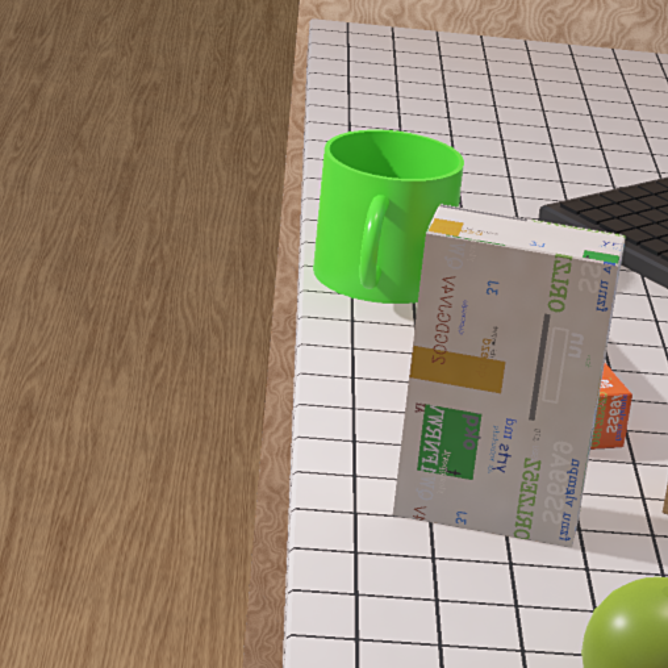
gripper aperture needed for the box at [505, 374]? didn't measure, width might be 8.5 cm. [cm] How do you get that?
Depth ~ 102.6 cm
Edge pixels: (410, 360), (599, 391)
Span in the image = sqrt((599 - 410)**2 + (391 - 360)**2) = 192 px
Focal length ~ 2120 px
Real span = depth * span in the image / focal length = 102.6 * 192 / 2120 = 9.3 cm
